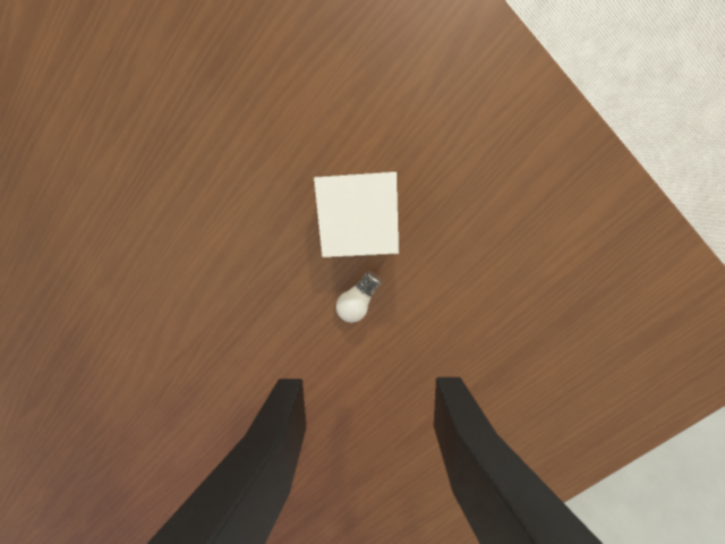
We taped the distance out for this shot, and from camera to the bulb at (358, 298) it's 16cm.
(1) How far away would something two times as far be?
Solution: 32cm
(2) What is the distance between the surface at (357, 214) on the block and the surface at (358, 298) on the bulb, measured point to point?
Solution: 5.1cm
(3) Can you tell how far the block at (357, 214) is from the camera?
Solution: 12.8cm
